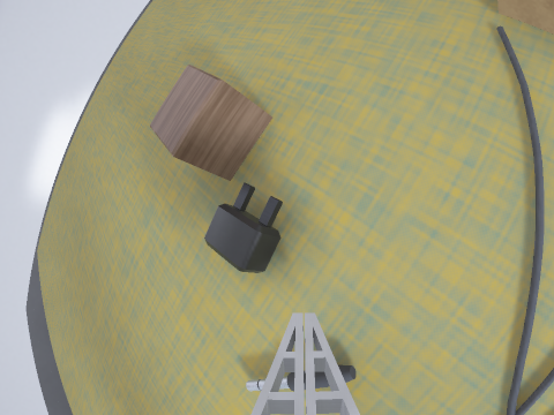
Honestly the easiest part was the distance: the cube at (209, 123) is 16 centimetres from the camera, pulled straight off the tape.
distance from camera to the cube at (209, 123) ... 16 centimetres
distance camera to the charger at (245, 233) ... 15 centimetres
